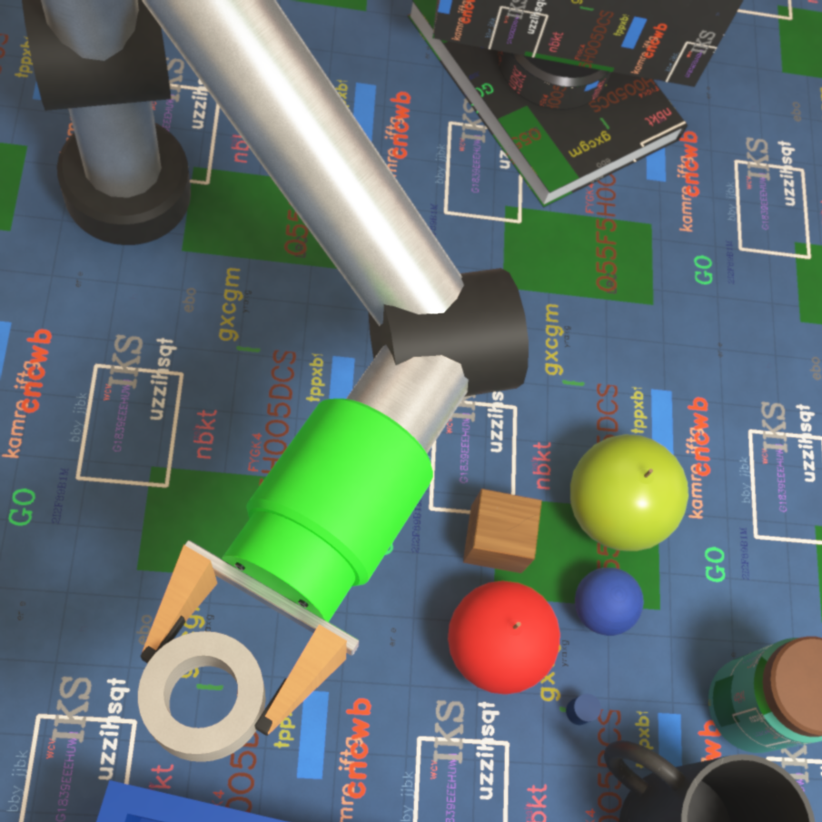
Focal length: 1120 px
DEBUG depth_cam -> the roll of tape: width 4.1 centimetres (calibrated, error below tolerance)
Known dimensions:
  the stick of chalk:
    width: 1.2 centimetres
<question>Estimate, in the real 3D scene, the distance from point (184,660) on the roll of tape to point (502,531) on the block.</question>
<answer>19.4 centimetres</answer>
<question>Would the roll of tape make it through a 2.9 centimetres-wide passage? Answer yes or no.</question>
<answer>no</answer>
